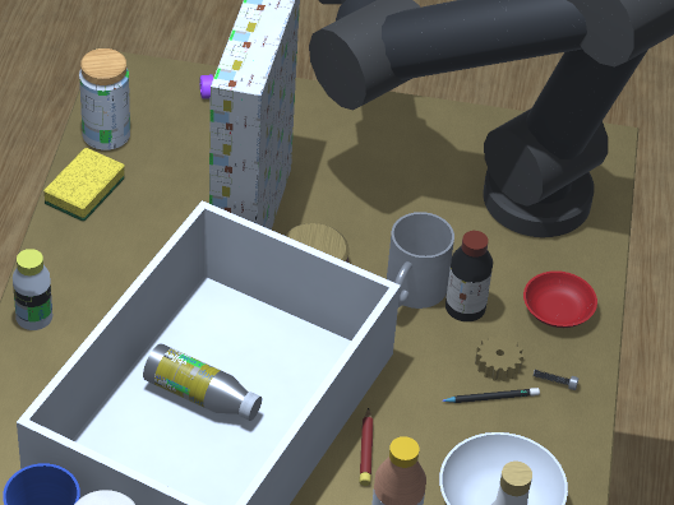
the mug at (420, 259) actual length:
0.11m
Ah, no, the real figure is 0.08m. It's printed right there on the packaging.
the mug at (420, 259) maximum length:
0.08m
